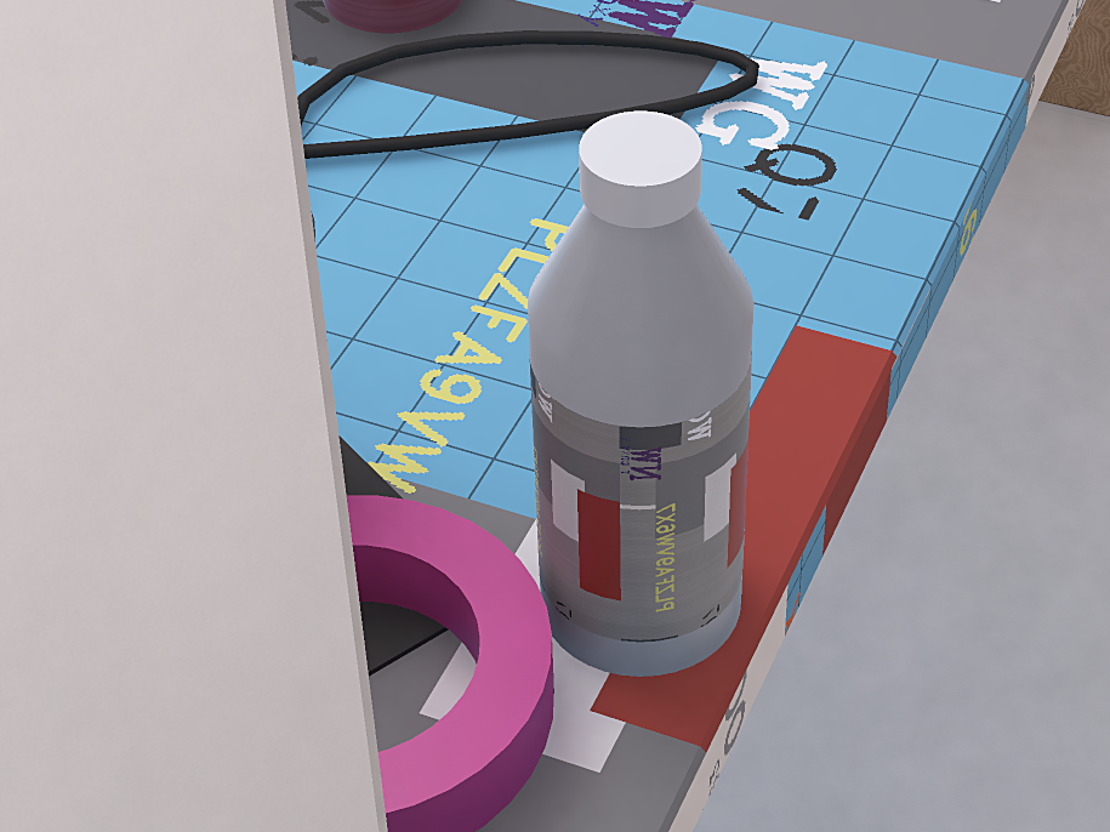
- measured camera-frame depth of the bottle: 0.592 metres.
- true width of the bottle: 0.057 metres.
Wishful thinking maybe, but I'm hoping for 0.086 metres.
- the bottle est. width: 0.057 metres.
